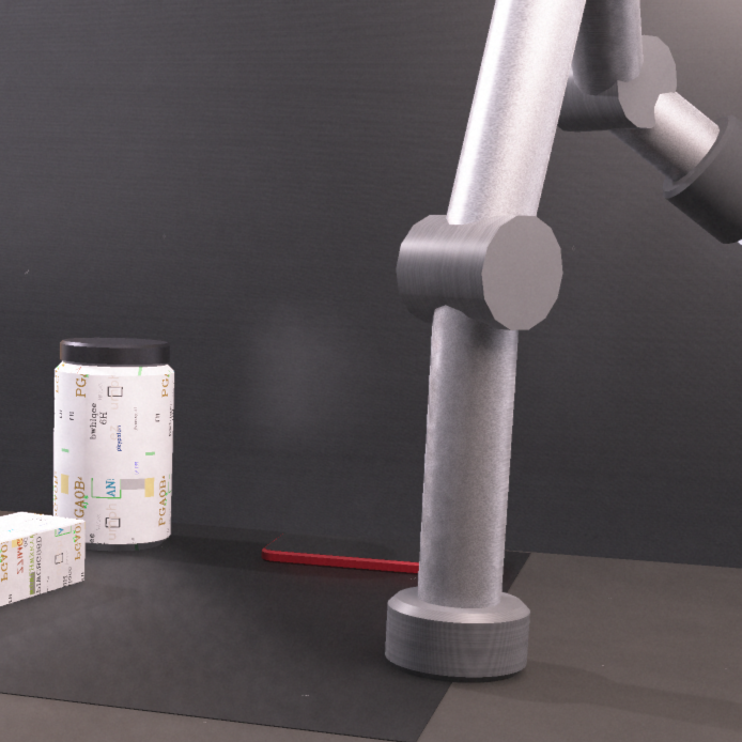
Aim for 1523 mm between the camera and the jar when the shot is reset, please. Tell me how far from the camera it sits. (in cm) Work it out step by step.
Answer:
Physical span ≈ 7.9 cm
Opposite edges: (55, 443), (171, 444)
Span in pixels = sqrt((171 - 55)^2 + (444 - 443)^2) = 116 px
Focal length ≈ 1580 px
Depth = focal length * physical span / span in pixels = 1580 * 7.9 / 116 = 107.6 cm
